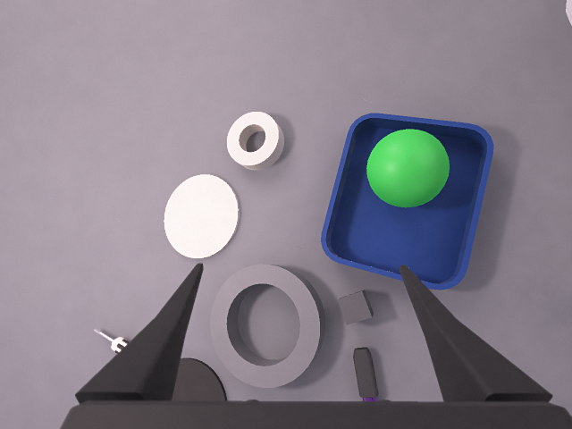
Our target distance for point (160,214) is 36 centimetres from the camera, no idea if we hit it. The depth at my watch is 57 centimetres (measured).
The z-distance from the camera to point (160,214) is 40 centimetres.
